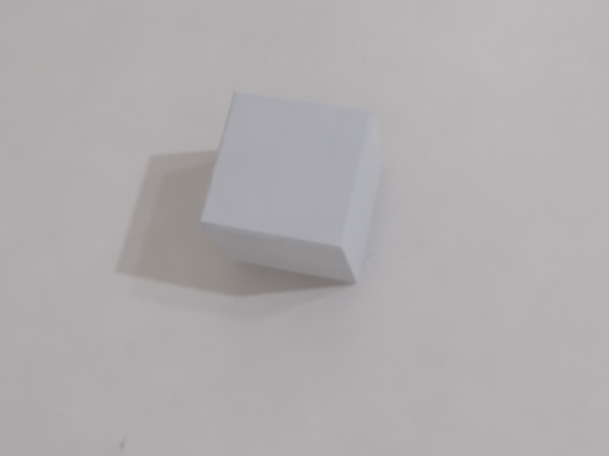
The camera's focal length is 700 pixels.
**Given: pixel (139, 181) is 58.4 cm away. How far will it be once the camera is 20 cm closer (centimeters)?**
38.4 cm.

